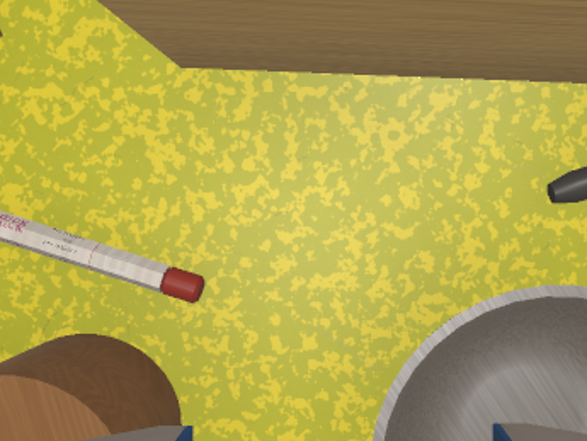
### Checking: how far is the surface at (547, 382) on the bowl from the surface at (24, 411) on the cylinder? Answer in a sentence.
Going straight from the surface at (547, 382) on the bowl to the surface at (24, 411) on the cylinder covers 14 cm.

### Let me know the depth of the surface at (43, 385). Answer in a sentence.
The range from the camera to the surface at (43, 385) is 14 cm.

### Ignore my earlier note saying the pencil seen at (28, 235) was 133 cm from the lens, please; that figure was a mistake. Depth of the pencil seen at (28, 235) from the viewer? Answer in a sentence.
The pencil seen at (28, 235) has a depth from the camera of 18 cm.

